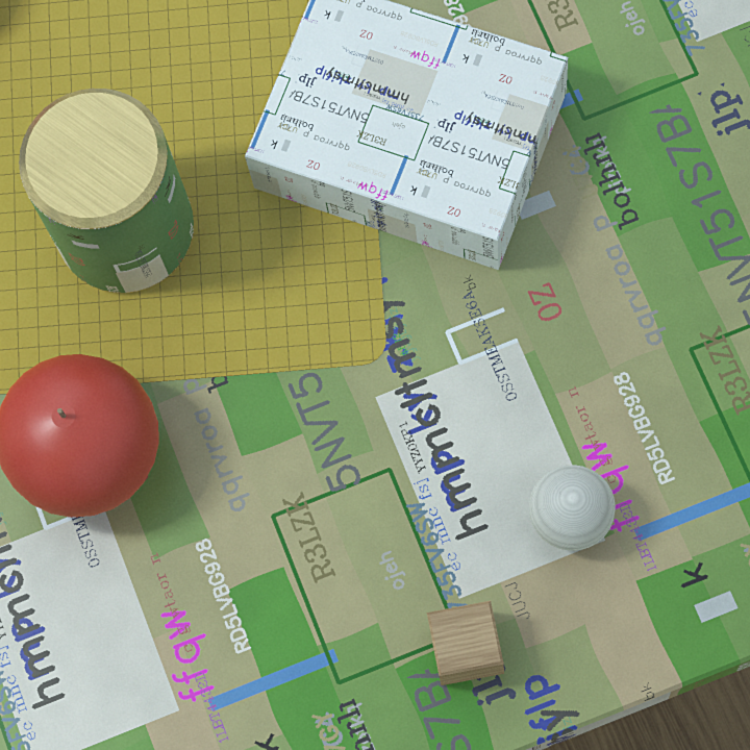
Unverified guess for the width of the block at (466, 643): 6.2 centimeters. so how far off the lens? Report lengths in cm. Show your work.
Physical span ≈ 3.1 cm
Endpoints: (434, 649), (497, 636)
Span in pixels = √((497 - 434)² + (649 - 636)²) = 64 px
Focal length ≈ 2410 px
Distance from the camera = focal length × physical span / span in pixels = 2410 × 3.1 / 64 = 116.7 cm
